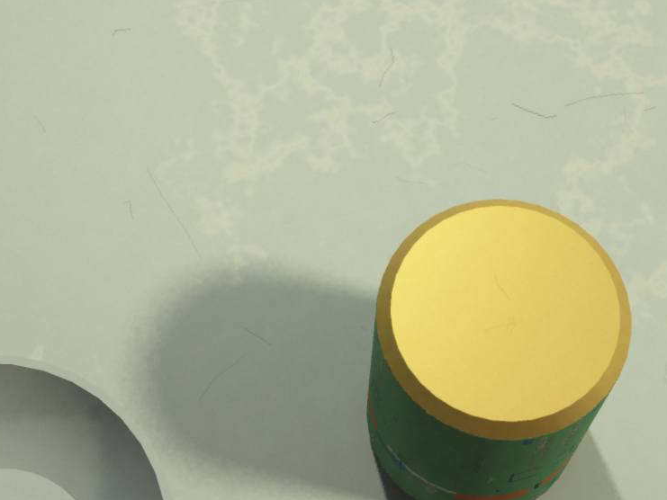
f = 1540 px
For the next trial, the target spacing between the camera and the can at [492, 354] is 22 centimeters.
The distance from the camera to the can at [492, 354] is 44 centimeters.
